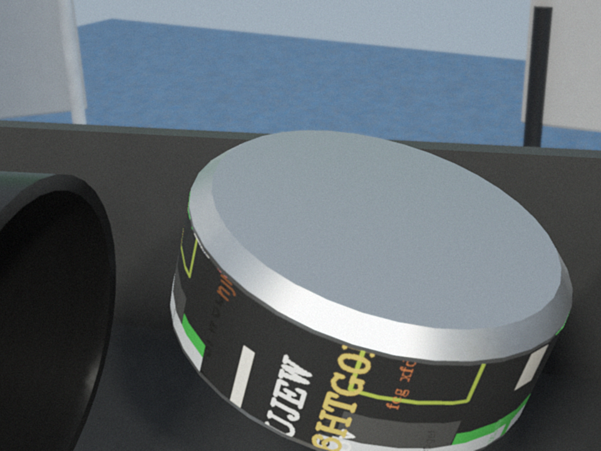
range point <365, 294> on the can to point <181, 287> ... 4.3 cm
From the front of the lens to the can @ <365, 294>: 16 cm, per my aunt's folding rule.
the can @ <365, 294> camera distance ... 16 cm
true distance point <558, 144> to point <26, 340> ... 328.3 cm
